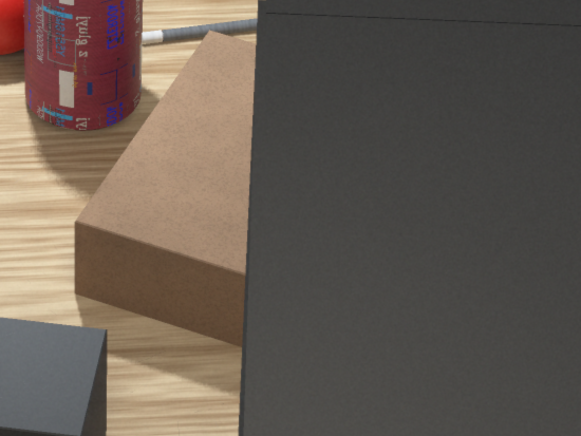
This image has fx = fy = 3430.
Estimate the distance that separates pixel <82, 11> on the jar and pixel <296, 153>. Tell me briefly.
About 75 centimetres.

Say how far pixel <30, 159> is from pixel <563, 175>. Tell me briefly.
Around 83 centimetres.

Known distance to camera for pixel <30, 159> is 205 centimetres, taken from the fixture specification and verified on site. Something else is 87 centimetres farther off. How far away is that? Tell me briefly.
It works out to 292 centimetres.

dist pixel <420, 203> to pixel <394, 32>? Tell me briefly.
Straight line: 10 centimetres.

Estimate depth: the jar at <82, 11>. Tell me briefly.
It's 200 centimetres away.

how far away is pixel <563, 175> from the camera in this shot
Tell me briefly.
The camera is 129 centimetres from pixel <563, 175>.

